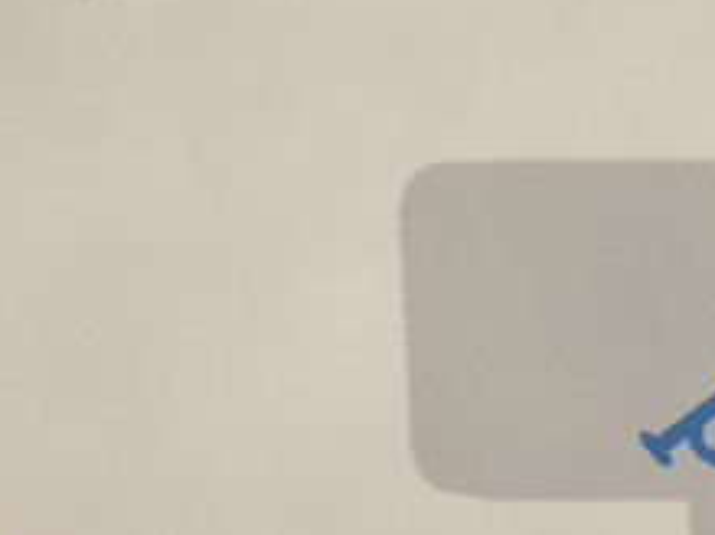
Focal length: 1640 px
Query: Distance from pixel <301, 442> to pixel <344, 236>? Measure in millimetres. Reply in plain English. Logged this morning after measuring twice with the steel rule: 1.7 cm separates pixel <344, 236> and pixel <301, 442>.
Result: Based on your figure, 17 mm.
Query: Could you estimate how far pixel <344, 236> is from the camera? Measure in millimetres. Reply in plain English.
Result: 123 mm.
